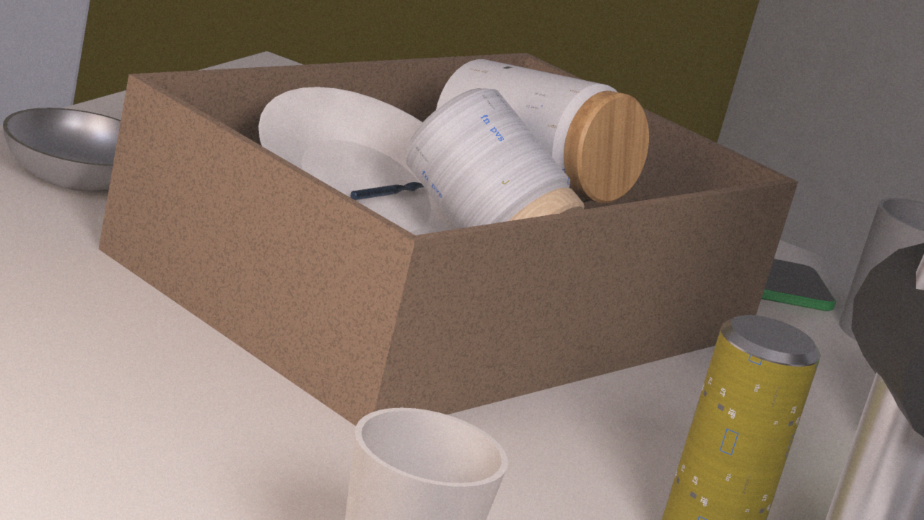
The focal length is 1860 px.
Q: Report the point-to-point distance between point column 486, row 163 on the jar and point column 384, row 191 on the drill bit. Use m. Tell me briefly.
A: Around 0.099 m.
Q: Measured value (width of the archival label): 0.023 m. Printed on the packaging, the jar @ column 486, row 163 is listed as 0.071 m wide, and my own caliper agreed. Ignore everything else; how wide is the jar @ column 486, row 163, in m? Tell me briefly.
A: From what you told me, 0.071 m.
